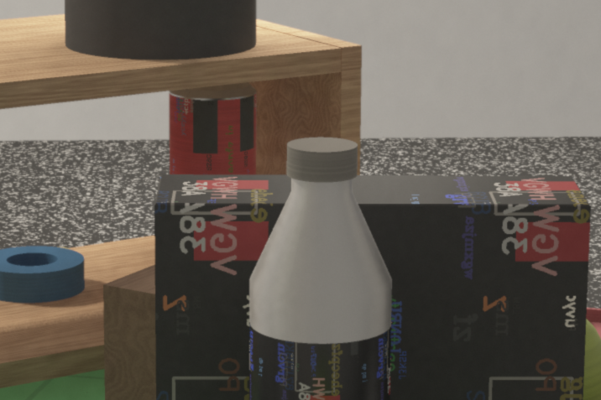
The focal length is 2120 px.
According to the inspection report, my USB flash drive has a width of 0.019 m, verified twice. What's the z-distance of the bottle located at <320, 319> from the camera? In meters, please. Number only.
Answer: 0.885
